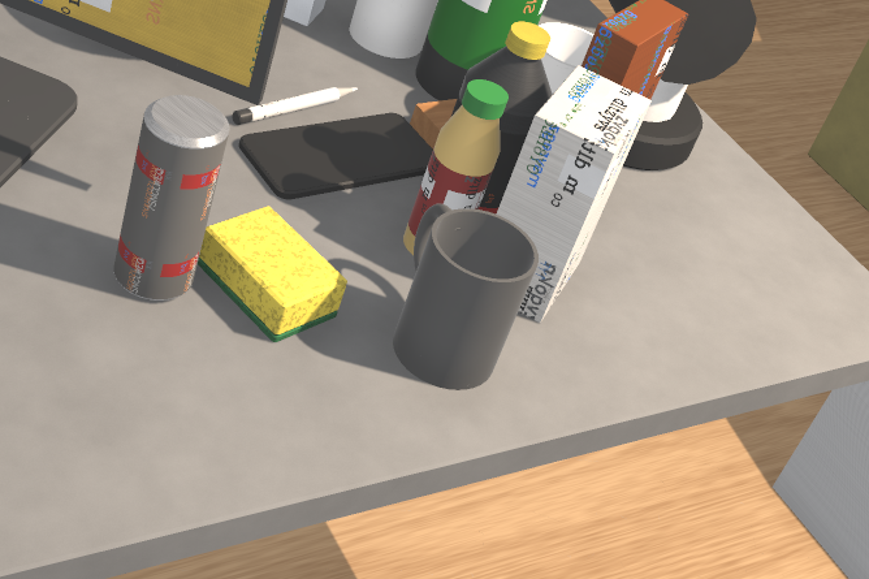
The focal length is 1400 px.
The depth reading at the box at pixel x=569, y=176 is 0.942 m.
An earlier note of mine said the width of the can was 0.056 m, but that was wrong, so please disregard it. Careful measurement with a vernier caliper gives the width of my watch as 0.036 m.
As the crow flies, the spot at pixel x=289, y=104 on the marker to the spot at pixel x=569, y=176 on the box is 0.281 m.
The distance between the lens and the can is 0.865 m.
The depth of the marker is 1.129 m.
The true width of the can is 0.052 m.
